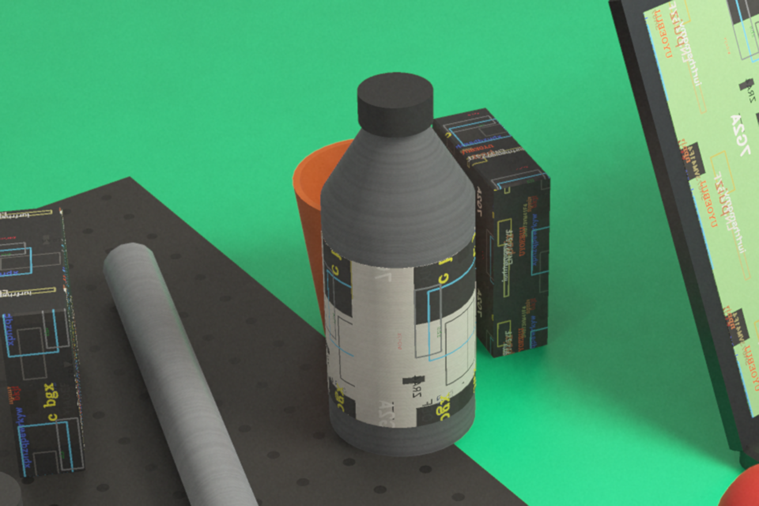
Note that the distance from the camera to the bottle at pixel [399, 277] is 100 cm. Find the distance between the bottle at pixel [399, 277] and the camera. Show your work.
Depth = 100.0 cm (given)
So the depth is 100.0 cm.
